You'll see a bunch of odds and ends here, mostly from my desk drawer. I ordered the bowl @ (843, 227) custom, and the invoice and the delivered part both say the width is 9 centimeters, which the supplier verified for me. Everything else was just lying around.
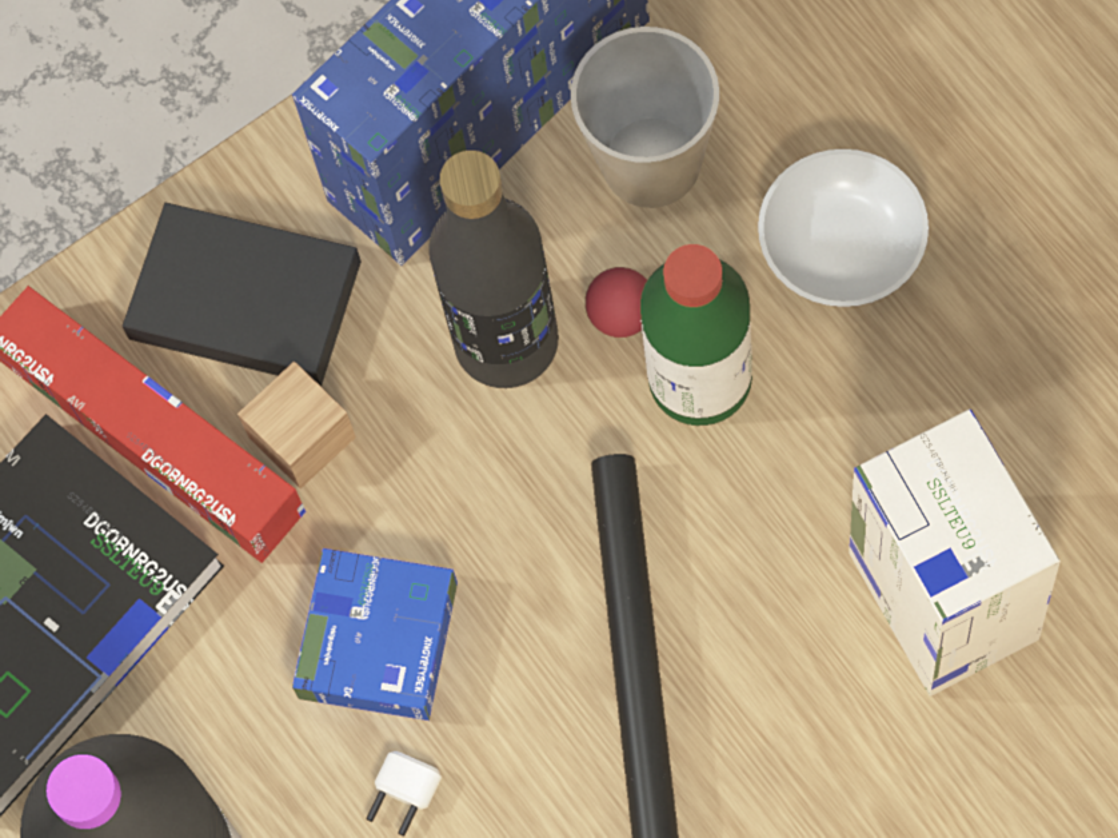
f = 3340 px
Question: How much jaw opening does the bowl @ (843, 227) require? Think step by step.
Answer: Actual size ≈ 9.0 cm (your figure)
So the width is 9.0 cm.
